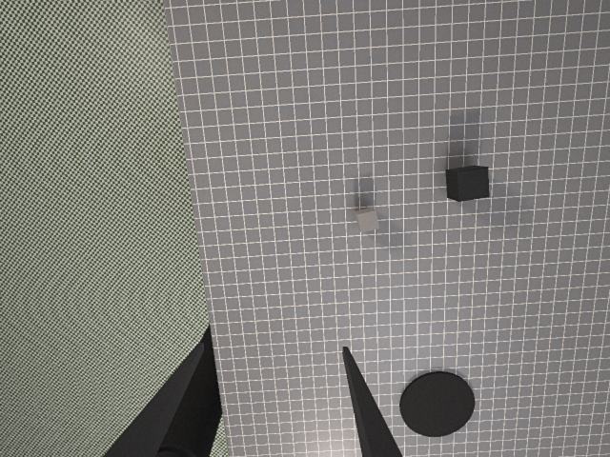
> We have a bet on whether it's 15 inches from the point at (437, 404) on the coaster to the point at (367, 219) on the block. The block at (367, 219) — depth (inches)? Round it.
Approx. 15 inches.
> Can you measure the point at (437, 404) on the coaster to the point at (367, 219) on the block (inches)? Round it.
Approx. 11 inches.
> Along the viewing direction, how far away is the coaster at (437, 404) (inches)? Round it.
Approx. 18 inches.
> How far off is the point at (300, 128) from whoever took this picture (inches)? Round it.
Approx. 15 inches.
